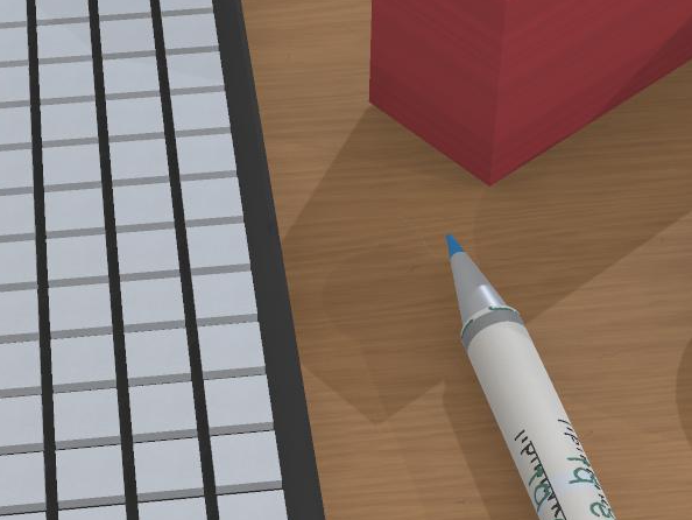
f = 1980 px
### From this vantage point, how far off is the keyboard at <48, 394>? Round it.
Approximately 50 centimeters.

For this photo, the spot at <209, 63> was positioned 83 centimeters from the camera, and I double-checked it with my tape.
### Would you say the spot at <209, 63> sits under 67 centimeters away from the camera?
no

